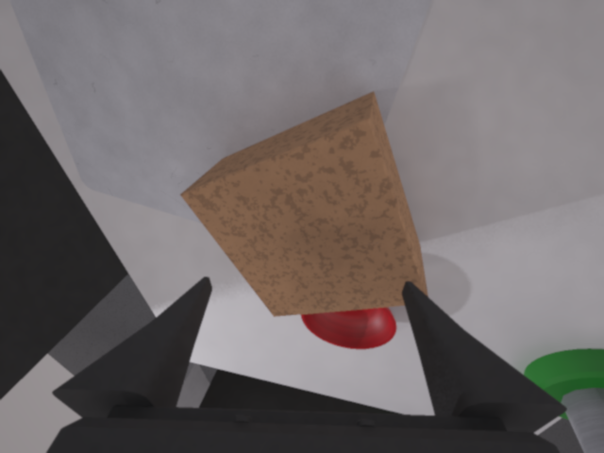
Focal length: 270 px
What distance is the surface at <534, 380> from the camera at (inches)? It's 9.7 inches away.
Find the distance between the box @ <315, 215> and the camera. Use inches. 5.6 inches or so.
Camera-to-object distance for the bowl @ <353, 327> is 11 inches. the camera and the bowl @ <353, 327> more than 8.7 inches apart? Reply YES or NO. YES
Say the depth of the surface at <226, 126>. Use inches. The depth is 7.4 inches.
